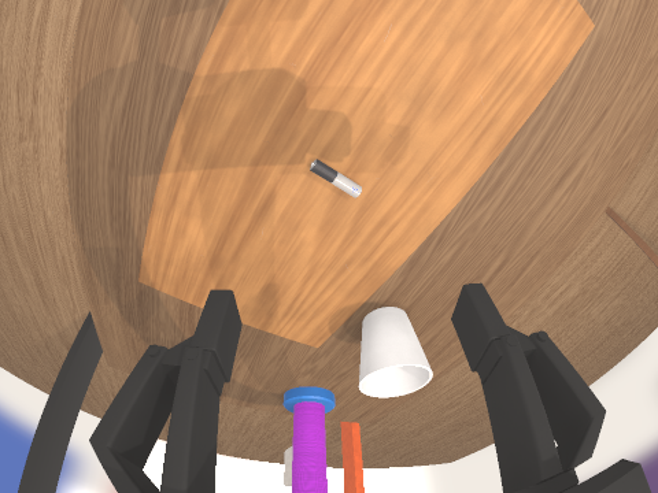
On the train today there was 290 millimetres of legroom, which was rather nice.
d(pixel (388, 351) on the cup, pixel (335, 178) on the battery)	175 millimetres
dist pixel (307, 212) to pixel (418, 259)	123 millimetres
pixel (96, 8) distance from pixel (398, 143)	269 millimetres
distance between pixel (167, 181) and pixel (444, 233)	259 millimetres
